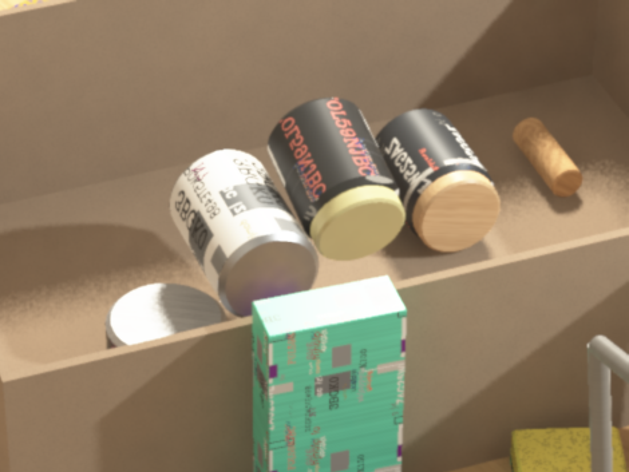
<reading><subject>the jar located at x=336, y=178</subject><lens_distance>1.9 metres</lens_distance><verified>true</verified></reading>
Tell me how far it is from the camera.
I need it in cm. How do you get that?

Depth ≈ 190.0 cm (given)
No estimate is needed, so the answer is 190.0 cm.
